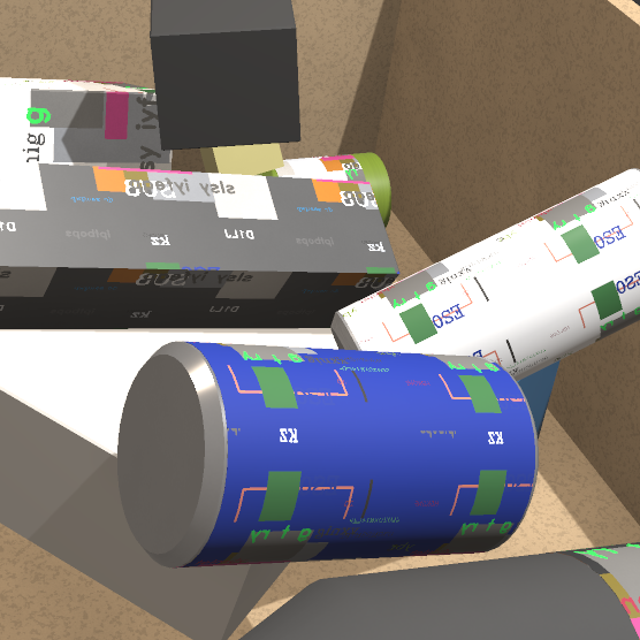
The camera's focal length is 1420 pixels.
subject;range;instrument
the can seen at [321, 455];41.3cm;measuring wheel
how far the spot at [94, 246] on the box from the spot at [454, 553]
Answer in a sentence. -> It comes to 16.4cm.
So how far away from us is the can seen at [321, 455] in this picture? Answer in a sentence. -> It's 41.3cm, as stated.
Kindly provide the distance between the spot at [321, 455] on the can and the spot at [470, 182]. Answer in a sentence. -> I get 40.7cm.
